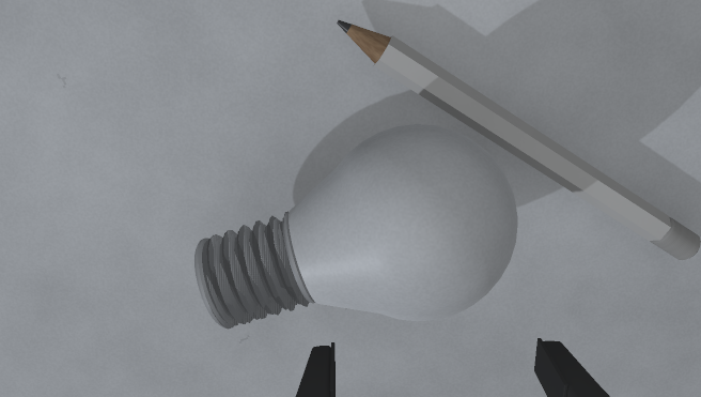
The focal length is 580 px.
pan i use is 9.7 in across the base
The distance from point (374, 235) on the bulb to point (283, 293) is 1.3 in.
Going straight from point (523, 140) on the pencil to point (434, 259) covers 2.1 in.
